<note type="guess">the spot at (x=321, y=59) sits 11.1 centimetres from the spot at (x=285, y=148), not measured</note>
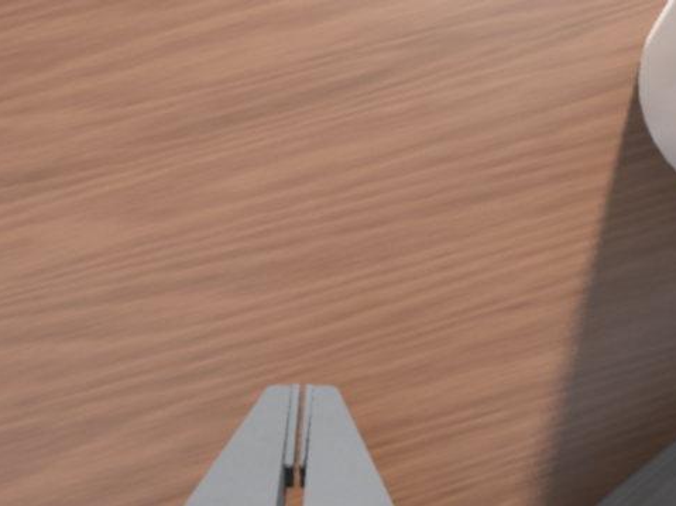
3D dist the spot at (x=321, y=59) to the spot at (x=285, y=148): 2.1 centimetres
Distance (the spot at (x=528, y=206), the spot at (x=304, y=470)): 7.1 centimetres
